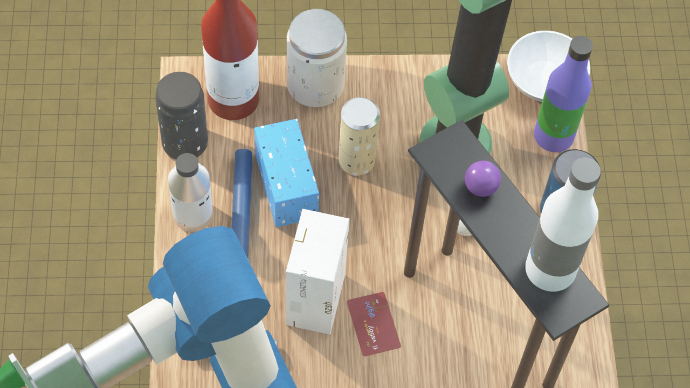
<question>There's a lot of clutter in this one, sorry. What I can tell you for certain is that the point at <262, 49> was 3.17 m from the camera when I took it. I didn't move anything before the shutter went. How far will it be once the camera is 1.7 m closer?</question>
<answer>1.47 m</answer>
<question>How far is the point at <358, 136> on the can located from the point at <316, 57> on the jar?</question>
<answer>around 0.13 m</answer>
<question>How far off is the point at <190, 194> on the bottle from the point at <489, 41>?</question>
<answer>around 0.45 m</answer>
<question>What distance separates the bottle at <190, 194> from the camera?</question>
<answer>around 1.99 m</answer>
